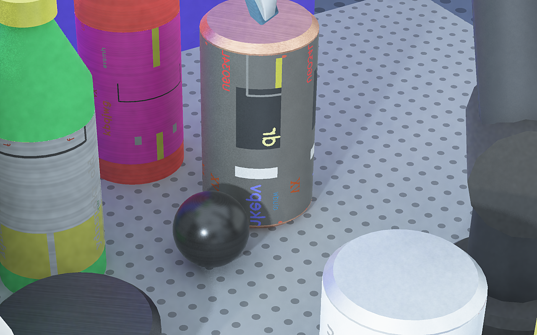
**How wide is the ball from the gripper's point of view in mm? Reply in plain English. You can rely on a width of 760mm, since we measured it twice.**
That 760mm doesn't fit this picture. I'd estimate 42mm.

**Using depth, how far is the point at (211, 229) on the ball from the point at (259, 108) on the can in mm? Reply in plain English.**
It's about 71mm.

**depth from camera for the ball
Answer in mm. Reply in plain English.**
That's 657mm.

